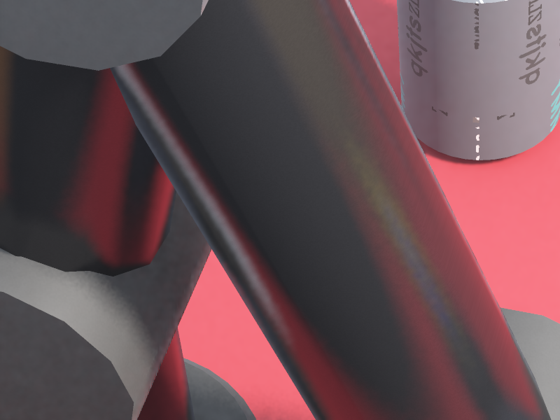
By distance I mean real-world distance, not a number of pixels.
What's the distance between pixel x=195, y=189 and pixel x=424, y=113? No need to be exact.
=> ~35 cm
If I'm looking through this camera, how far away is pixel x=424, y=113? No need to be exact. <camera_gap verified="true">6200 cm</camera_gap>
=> I think there's been a mix-up: it looks like 90 cm, not 6200 cm.
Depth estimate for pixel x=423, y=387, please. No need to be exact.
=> ~61 cm
